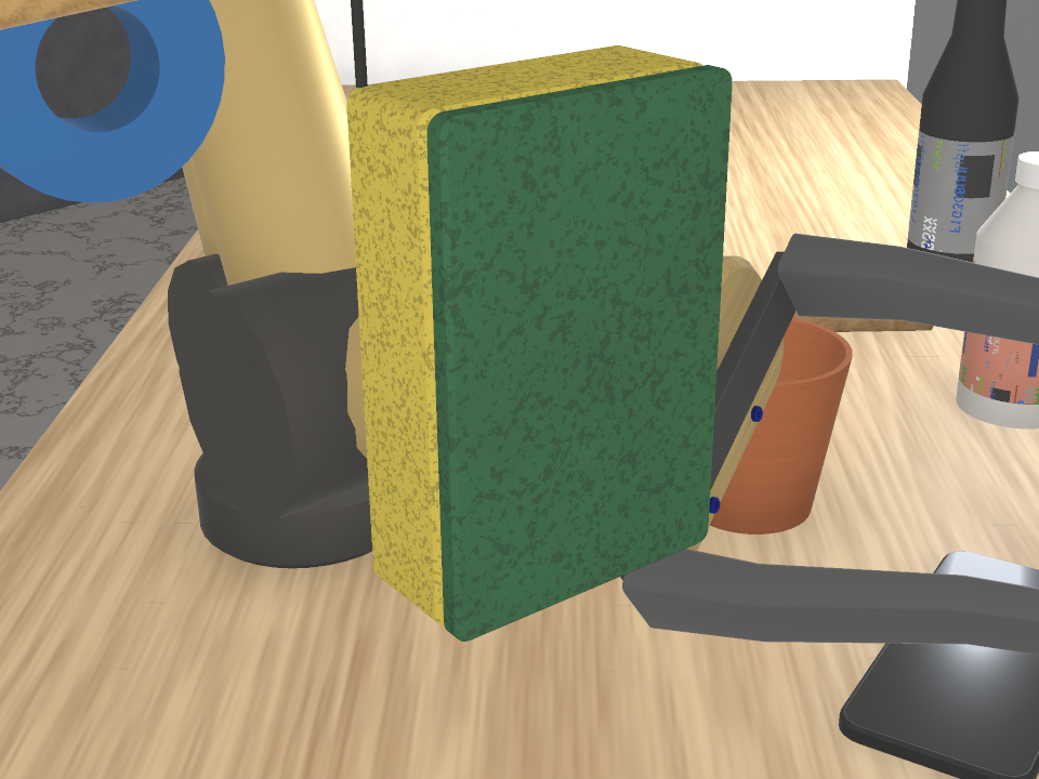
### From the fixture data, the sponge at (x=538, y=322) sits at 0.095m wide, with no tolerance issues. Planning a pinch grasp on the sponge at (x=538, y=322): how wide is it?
0.095m

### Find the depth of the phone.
0.713m

